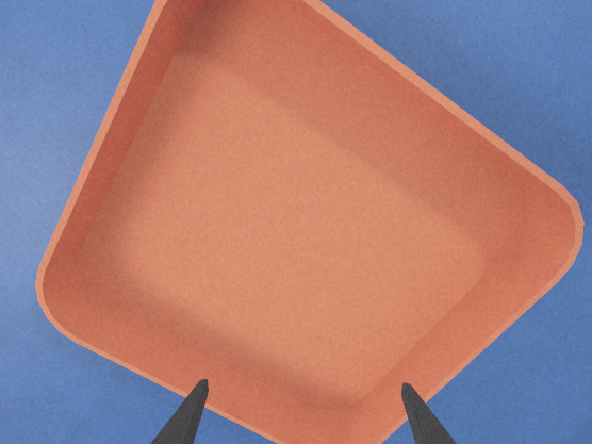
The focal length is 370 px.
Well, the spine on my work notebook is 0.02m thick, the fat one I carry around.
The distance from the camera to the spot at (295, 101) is 0.233m.
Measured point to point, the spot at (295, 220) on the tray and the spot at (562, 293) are 0.207m apart.
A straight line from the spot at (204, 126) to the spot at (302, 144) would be 0.064m long.
